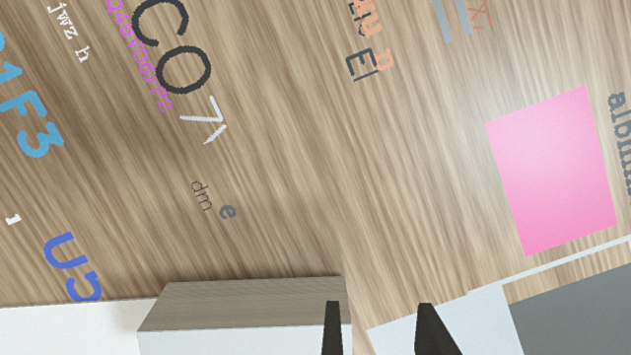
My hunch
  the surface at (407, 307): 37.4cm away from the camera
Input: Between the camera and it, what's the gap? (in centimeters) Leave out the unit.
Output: 27.1
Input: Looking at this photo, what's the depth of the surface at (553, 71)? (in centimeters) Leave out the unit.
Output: 23.2
